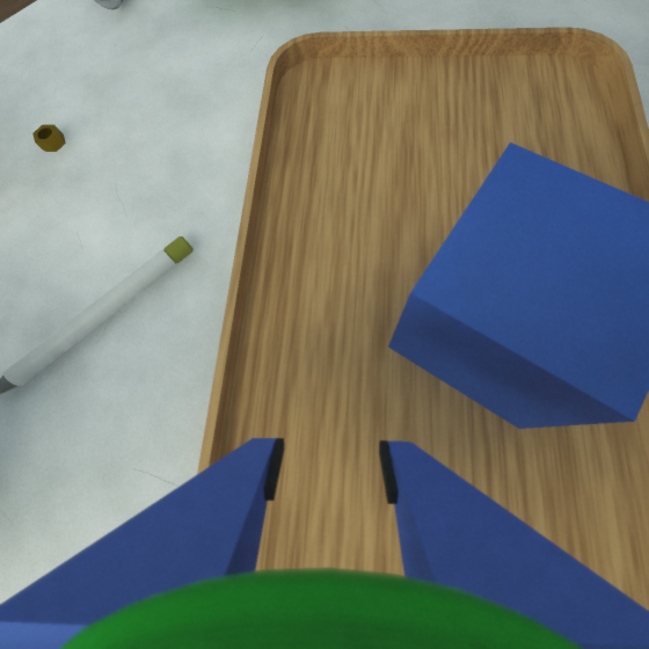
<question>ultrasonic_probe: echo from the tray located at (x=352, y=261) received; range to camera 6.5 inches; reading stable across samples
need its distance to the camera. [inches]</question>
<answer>6.5</answer>
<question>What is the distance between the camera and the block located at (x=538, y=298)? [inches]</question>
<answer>3.6</answer>
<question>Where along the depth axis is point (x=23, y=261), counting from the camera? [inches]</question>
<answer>7.1</answer>
